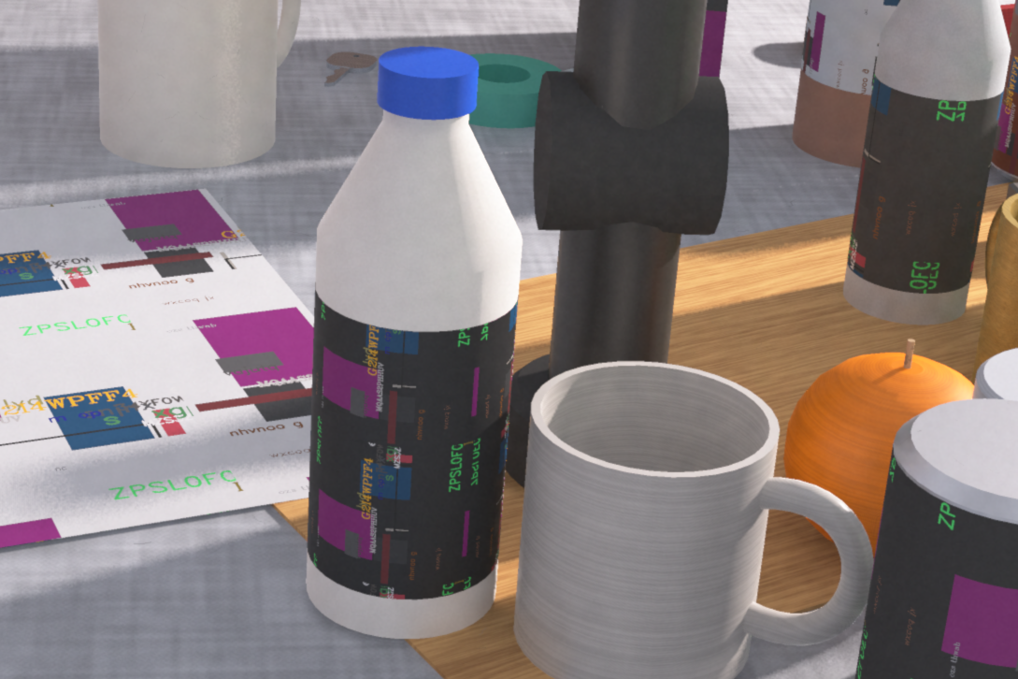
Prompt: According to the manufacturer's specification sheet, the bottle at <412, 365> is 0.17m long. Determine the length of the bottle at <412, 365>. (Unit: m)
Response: 0.17m.

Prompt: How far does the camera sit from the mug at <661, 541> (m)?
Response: About 0.57m.

